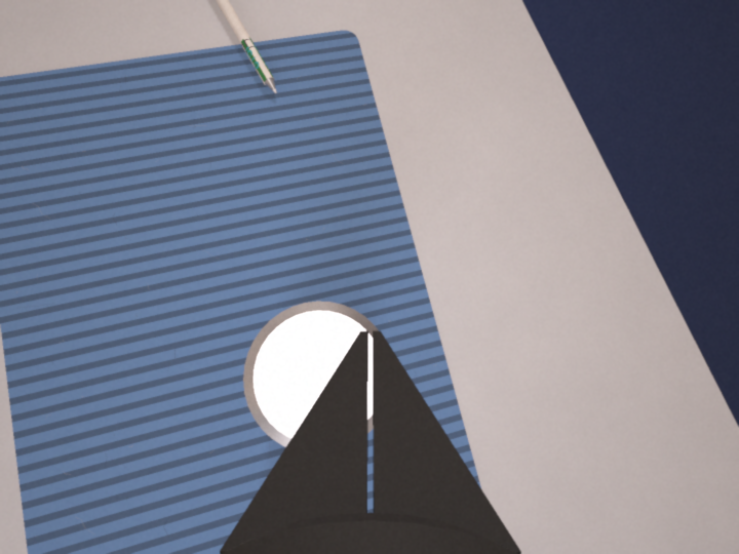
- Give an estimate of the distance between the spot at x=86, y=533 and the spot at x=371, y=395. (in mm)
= 217
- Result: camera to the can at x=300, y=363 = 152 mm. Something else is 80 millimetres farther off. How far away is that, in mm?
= 232
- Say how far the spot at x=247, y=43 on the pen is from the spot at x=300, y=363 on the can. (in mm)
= 260
